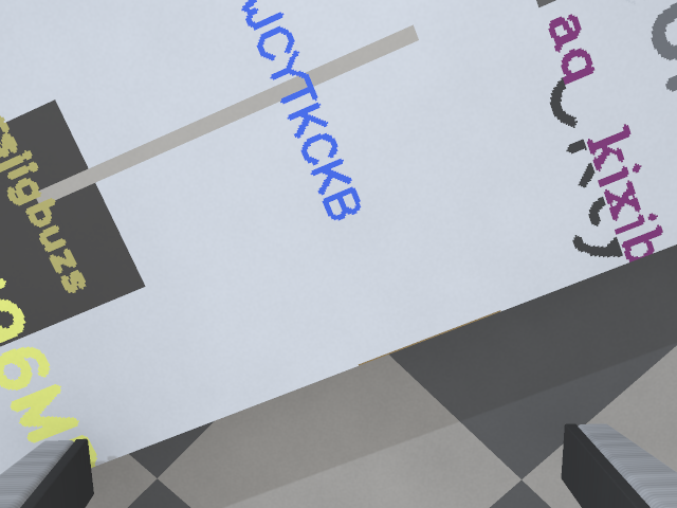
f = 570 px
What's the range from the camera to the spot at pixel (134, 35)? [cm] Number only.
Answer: 10.4
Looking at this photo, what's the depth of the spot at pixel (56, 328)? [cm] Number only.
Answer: 11.5
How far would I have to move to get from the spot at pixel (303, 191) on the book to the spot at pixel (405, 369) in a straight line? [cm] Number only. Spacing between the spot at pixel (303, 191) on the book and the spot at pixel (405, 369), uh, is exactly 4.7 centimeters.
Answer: 4.7
